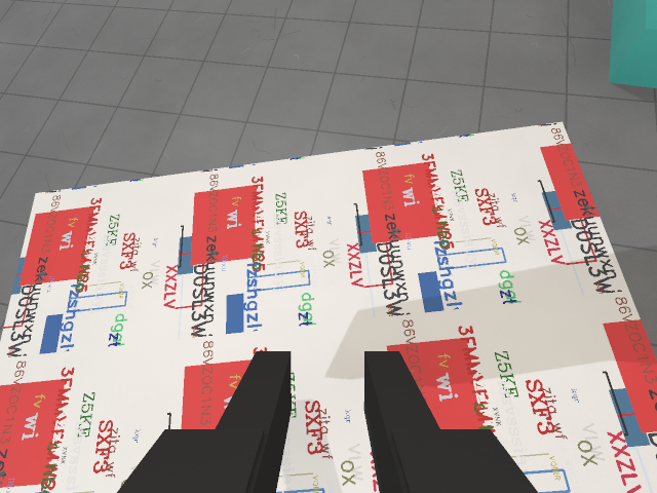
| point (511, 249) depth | 19 centimetres |
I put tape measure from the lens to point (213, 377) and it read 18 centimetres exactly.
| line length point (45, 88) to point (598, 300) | 34 centimetres |
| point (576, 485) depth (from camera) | 15 centimetres |
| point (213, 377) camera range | 18 centimetres |
